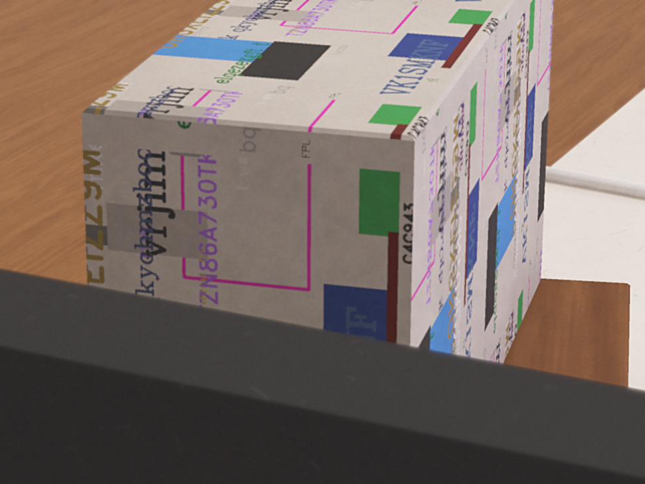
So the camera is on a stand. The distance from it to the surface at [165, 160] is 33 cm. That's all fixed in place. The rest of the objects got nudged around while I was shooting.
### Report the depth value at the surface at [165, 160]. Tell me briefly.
The range from the camera to the surface at [165, 160] is 33 cm.

